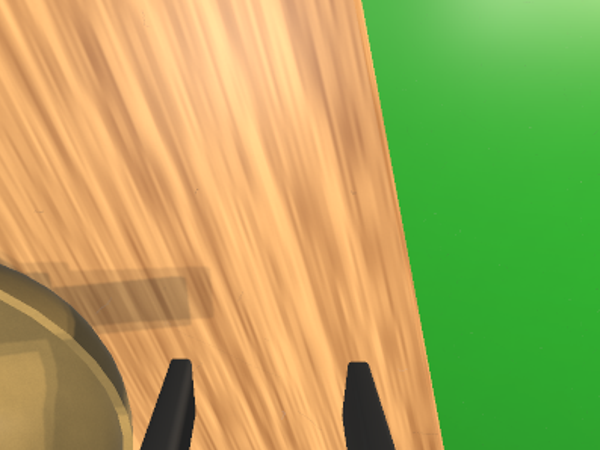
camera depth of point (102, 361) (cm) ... 13.4
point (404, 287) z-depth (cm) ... 16.1
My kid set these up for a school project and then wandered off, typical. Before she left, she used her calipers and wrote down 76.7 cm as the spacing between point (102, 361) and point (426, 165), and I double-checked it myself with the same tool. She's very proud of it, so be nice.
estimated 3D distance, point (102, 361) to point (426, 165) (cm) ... 76.7
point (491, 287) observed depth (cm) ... 96.5
